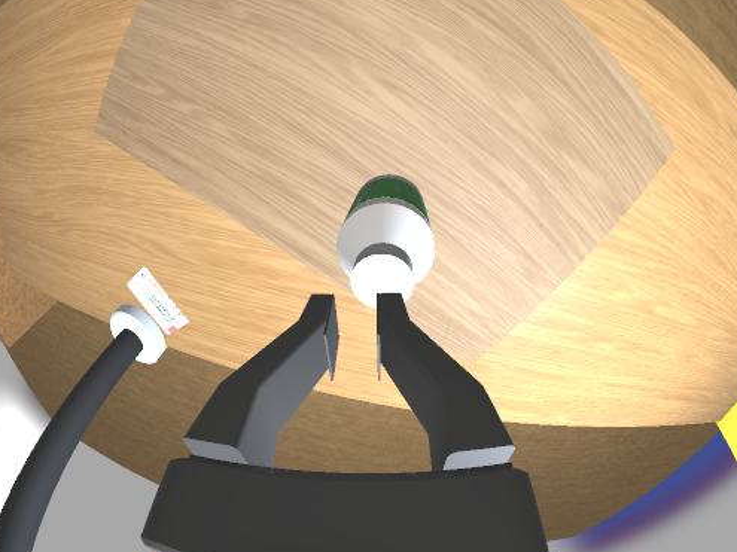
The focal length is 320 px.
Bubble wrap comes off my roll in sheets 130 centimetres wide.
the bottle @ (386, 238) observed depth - 15.6 centimetres.
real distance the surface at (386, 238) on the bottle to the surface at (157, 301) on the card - 31.8 centimetres.
